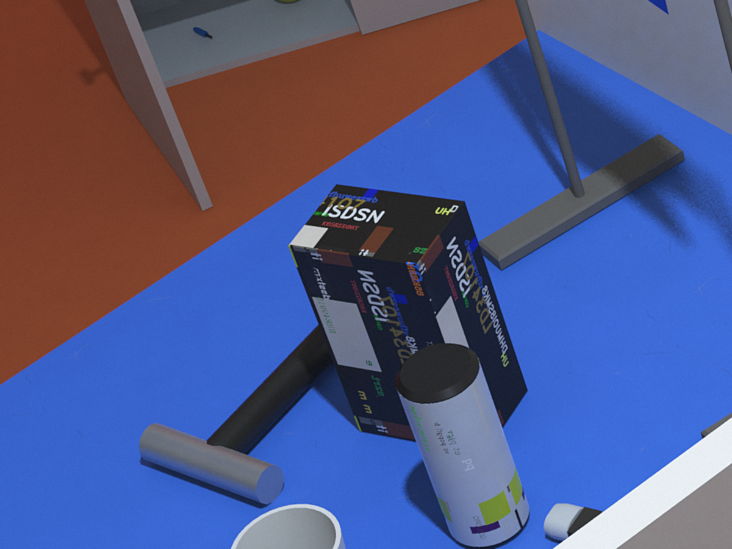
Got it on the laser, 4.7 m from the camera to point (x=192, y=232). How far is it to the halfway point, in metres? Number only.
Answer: 2.35
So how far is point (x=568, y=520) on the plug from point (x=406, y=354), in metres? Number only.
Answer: 0.21
